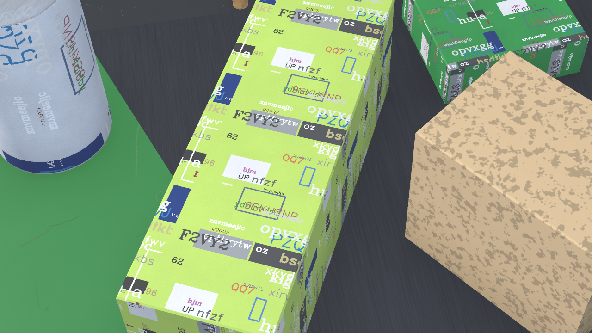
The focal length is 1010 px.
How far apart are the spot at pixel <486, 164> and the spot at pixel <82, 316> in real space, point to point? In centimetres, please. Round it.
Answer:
21
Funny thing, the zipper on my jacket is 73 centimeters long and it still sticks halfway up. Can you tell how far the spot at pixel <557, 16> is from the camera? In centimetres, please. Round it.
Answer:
58
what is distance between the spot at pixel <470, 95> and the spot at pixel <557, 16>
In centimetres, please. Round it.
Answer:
14
